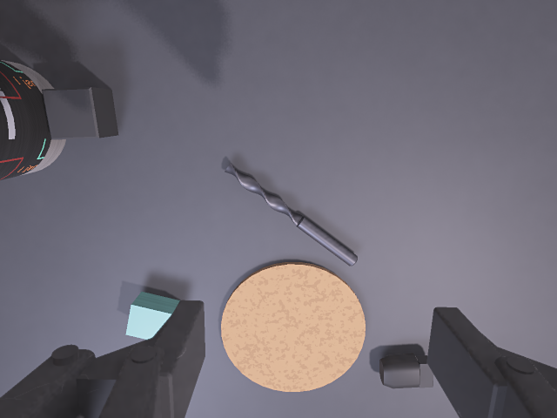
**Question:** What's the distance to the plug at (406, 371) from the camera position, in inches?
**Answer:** 9.3 inches

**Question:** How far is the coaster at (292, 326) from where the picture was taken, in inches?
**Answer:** 9.5 inches

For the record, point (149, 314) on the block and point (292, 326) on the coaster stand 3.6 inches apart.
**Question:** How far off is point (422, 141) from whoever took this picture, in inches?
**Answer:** 8.5 inches

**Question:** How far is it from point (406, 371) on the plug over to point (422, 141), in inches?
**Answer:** 5.8 inches

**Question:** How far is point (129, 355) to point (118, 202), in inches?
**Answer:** 6.8 inches

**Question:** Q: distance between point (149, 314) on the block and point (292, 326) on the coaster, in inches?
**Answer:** 3.6 inches

